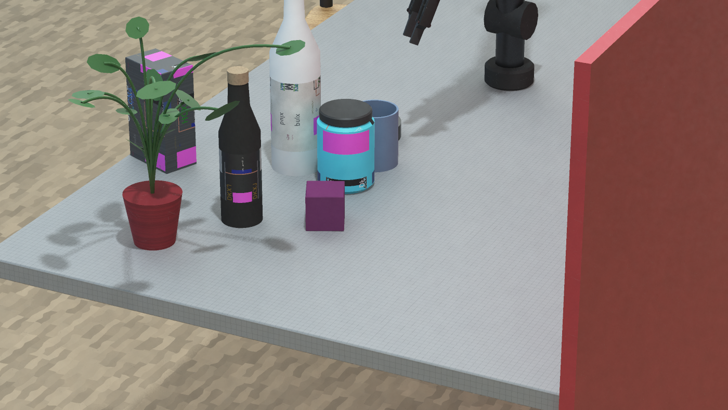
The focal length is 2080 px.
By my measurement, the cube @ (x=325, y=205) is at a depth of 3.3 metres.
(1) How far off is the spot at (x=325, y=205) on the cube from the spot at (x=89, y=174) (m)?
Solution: The distance from the spot at (x=325, y=205) on the cube to the spot at (x=89, y=174) is 2.17 metres.
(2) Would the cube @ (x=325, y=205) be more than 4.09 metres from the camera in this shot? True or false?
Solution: false
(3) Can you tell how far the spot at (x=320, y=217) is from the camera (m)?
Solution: The camera is separated from the spot at (x=320, y=217) by 3.31 metres.
